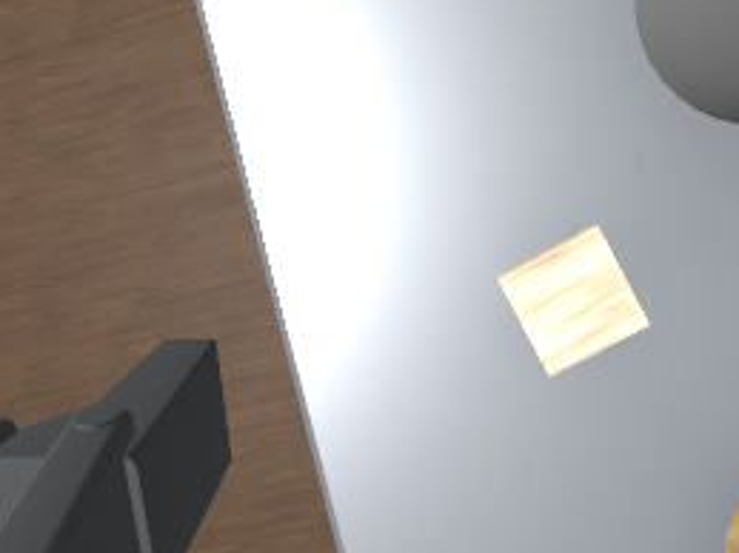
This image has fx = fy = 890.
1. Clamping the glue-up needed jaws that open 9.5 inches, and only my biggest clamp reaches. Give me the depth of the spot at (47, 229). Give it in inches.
46.5 inches
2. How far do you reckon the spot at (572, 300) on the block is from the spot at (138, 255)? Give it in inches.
41.7 inches
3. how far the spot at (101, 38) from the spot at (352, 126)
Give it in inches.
41.9 inches
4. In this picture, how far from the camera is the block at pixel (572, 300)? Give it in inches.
6 inches
